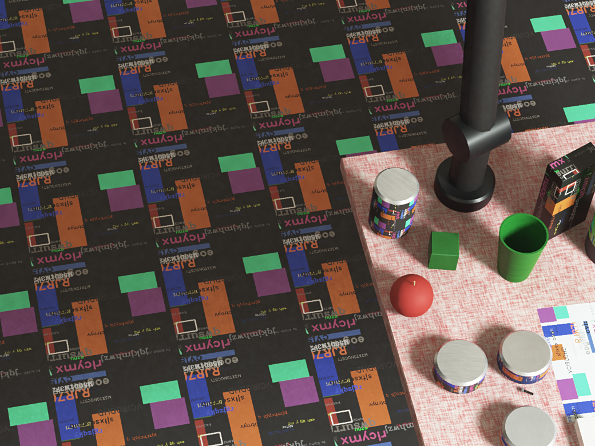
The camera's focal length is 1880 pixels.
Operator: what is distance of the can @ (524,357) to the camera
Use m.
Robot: 2.97 metres
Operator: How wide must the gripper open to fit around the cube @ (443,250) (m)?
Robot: 0.05 metres
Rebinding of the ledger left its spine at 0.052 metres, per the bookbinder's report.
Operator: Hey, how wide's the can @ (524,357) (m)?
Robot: 0.08 metres
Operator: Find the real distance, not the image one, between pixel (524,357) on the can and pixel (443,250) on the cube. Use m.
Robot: 0.22 metres
